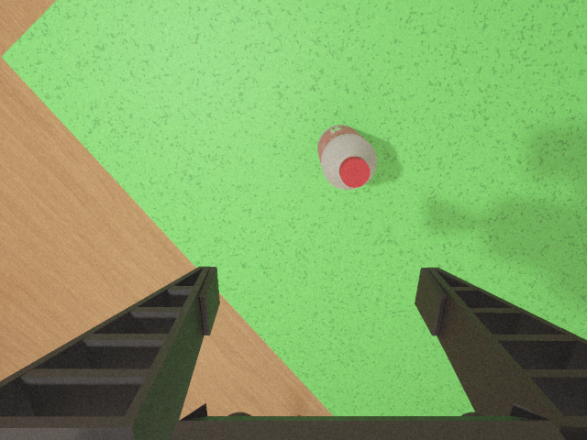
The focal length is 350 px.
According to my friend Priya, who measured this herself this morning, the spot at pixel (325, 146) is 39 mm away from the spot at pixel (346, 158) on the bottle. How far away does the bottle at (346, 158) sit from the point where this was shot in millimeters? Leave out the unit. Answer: 287
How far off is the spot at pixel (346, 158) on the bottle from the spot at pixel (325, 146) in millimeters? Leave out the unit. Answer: 39
